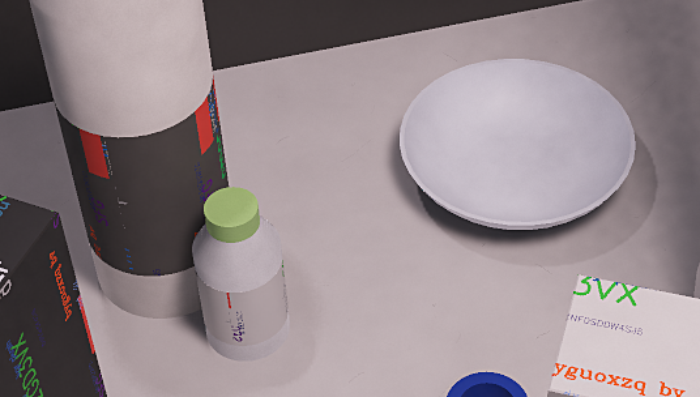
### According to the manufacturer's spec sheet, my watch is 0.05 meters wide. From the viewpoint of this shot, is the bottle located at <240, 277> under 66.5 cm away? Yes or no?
No

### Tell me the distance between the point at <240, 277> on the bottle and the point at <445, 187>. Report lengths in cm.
18.7

